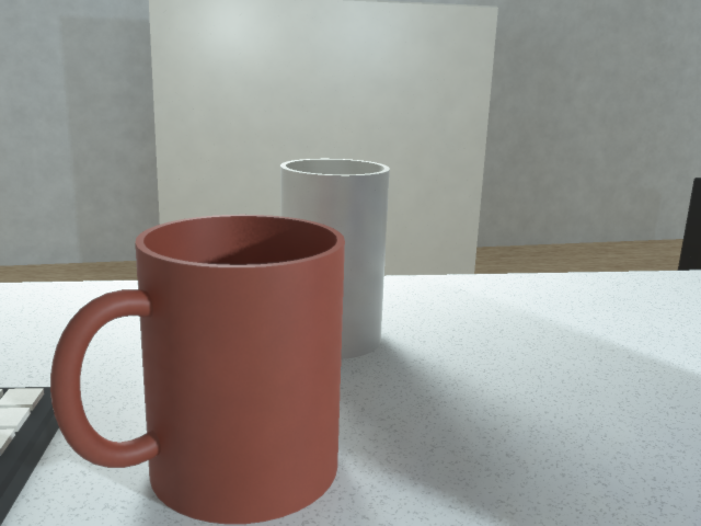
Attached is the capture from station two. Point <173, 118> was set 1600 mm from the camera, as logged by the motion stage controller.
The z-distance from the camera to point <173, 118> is 1600 mm.
